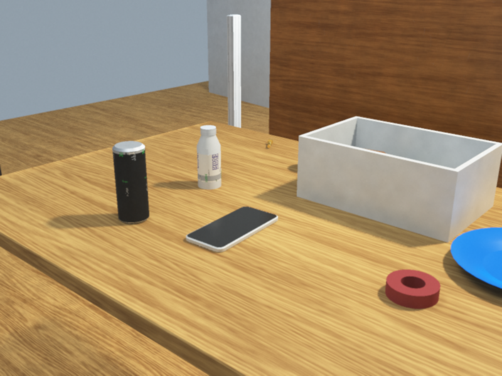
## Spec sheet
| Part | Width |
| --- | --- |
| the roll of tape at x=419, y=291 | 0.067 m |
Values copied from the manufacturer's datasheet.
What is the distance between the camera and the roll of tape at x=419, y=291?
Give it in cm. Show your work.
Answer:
Real size ≈ 6.7 cm (as stated)
Edge pixels: (386, 285), (439, 293)
Apparent size = √((439 − 386)² + (293 − 285)²) = 54 px
Focal length ≈ 570 px
Depth = focal length × real size ÷ apparent size = 570 × 6.7 ÷ 54 = 70.7 cm
